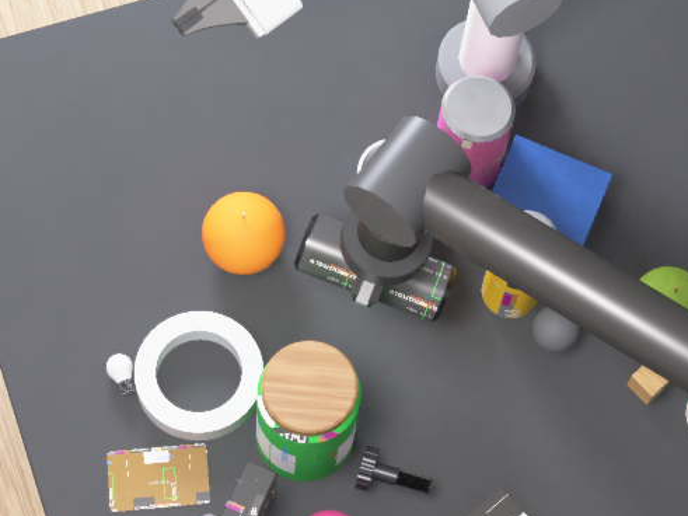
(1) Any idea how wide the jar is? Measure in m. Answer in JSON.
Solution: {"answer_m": 0.08}
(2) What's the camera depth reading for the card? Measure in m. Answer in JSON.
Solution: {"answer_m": 1.74}
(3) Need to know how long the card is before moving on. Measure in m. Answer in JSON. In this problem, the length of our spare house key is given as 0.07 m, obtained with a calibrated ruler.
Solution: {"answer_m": 0.09}
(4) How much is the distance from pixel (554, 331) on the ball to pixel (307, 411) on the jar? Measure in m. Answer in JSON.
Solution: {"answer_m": 0.27}
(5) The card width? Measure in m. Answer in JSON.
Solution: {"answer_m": 0.05}
